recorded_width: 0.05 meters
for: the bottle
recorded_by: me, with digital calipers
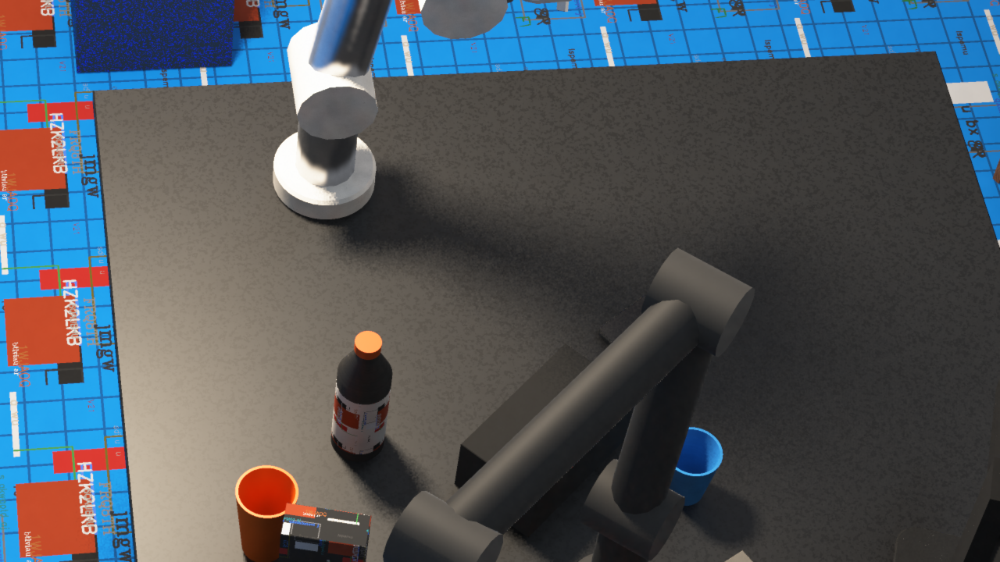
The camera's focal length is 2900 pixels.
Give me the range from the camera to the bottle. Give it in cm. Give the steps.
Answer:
Real span = 5.0 cm, as given
Edge pixels: (335, 393), (389, 399)
Span in the image = √((389 − 335)² + (399 − 393)²) = 54 px
Depth = focal length × real span ÷ span in the image = 2900 × 5.0 ÷ 54 = 268.5 cm
